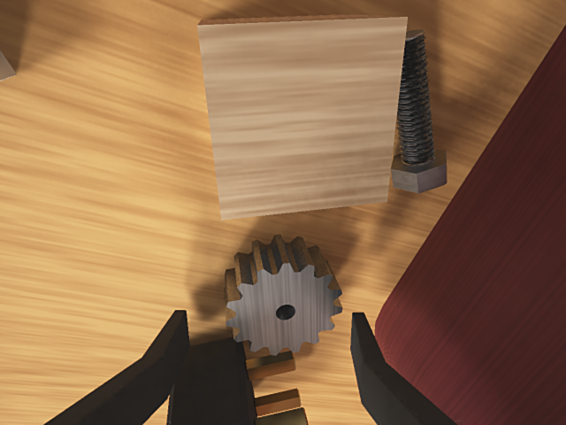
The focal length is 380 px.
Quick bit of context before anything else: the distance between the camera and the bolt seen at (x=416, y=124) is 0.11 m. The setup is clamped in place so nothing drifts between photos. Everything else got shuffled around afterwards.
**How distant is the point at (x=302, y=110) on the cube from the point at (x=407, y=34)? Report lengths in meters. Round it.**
Straight line: 0.05 m.

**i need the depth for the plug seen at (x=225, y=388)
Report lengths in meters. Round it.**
0.13 m from the camera.

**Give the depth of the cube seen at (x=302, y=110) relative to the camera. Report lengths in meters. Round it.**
That's 0.08 m.

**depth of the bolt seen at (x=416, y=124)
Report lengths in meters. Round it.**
0.11 m.

